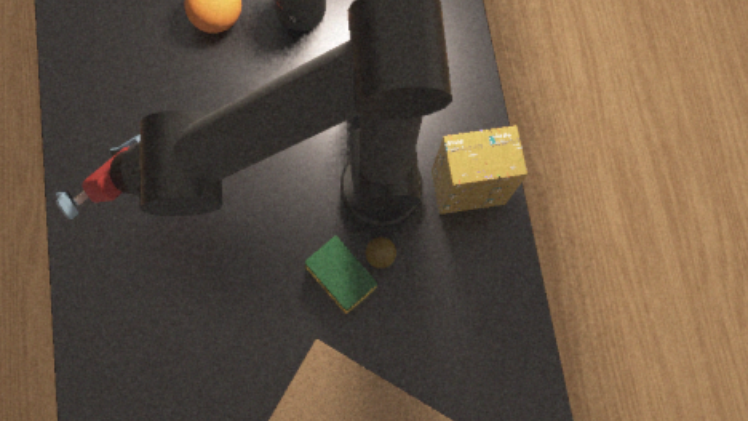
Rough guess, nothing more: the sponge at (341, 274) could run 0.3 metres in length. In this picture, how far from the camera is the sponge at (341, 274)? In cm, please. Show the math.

Actual span ≈ 8.6 cm
Opposite edges: (319, 250), (362, 298)
Span in pixels = √((362 − 319)² + (298 − 250)²) = 64 px
Focal length ≈ 940 px
Depth = focal length × actual span ÷ span in pixels = 940 × 8.6 ÷ 64 = 126.3 cm
